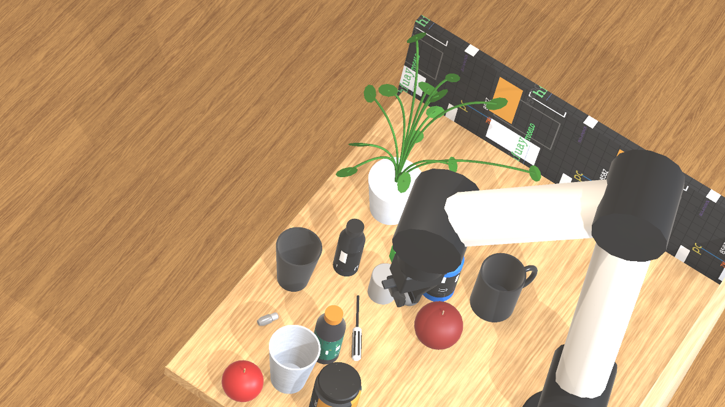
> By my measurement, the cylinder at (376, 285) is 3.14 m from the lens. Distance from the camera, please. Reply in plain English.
Measured from the camera, the cylinder at (376, 285) is 3.14 m away.
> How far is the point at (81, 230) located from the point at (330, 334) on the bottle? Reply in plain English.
The straight-line distance between the point at (330, 334) on the bottle and the point at (81, 230) is 1.03 m.
